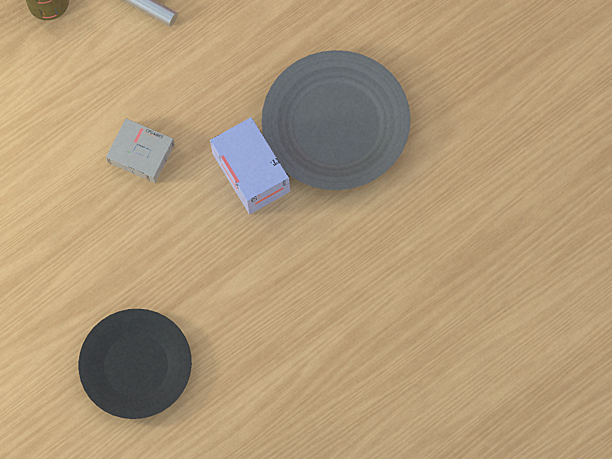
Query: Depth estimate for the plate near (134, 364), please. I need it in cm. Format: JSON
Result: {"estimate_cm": 348}
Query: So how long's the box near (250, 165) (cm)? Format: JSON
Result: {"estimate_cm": 13}
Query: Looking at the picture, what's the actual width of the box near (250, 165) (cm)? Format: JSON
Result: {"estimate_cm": 8}
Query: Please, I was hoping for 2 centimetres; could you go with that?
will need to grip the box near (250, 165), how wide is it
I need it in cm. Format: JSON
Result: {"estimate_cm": 8}
